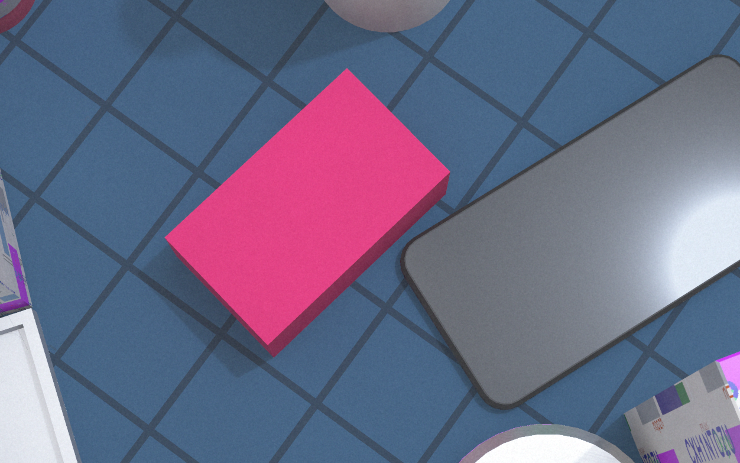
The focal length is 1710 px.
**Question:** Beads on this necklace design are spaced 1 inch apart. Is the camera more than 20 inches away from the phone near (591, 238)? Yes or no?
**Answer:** Yes

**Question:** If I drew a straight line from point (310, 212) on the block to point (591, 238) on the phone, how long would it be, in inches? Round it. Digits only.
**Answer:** 4

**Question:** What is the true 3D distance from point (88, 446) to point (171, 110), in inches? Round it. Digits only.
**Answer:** 5

